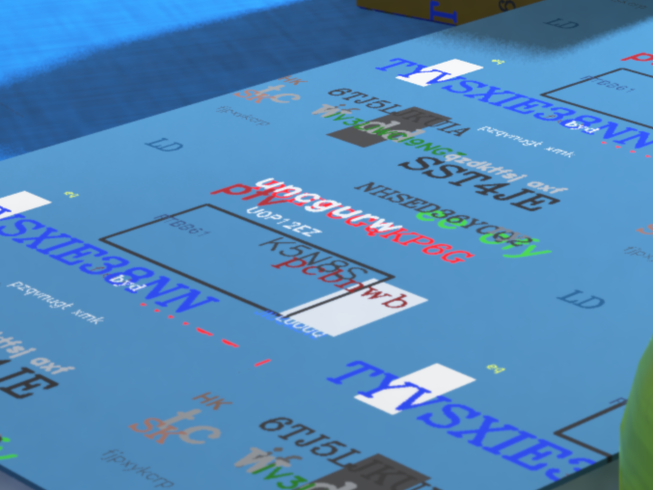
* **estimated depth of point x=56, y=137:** 55.1 cm
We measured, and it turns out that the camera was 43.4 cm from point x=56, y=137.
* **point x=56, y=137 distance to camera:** 43.4 cm
